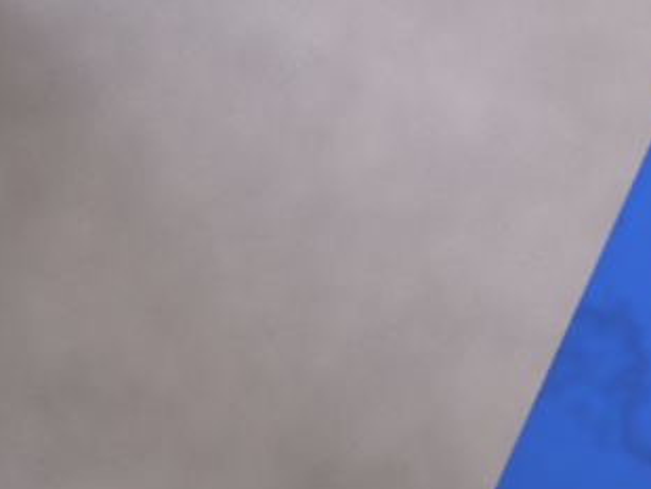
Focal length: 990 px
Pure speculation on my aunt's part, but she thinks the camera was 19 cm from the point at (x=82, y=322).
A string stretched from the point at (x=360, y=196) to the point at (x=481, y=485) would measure 7 cm.
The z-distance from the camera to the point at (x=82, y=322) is 21 cm.
